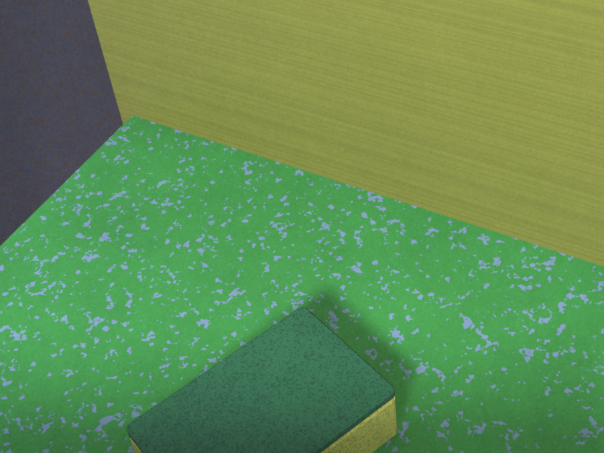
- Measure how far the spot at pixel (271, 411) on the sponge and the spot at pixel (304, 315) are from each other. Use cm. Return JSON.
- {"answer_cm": 6.1}
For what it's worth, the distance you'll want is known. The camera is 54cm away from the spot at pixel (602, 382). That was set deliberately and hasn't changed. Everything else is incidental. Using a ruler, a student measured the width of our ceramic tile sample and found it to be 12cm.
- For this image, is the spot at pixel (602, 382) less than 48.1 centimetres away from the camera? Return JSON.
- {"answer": false}
